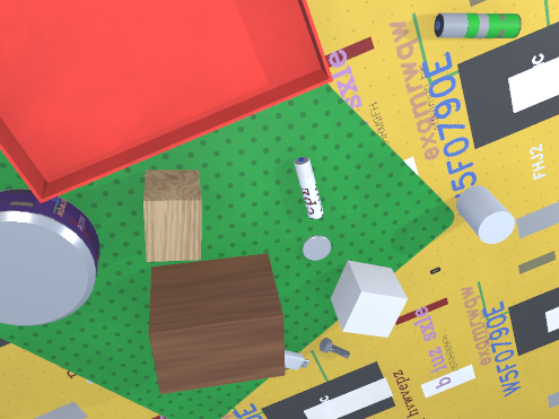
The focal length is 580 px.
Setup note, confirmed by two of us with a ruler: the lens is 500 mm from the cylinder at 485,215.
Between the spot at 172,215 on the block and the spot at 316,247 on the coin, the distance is 155 mm.
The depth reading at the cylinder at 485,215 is 500 mm.
